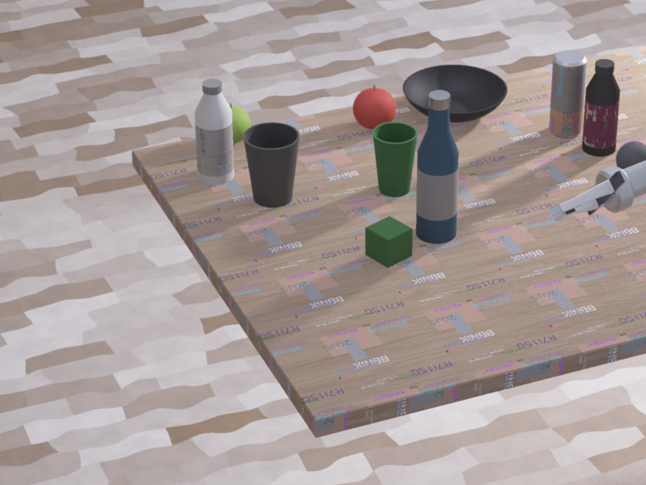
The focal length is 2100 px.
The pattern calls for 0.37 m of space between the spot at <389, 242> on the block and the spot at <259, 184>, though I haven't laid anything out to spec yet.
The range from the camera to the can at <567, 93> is 3.31 m.
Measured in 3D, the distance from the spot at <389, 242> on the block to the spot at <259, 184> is 0.26 m.
